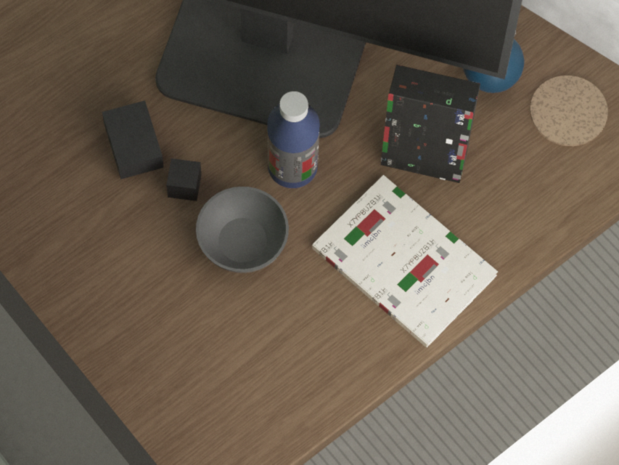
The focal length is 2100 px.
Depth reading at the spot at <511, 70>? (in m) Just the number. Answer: 2.37
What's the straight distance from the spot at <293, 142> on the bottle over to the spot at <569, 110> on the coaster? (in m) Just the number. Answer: 0.35
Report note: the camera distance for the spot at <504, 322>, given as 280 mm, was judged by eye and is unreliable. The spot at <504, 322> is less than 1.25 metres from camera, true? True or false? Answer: false
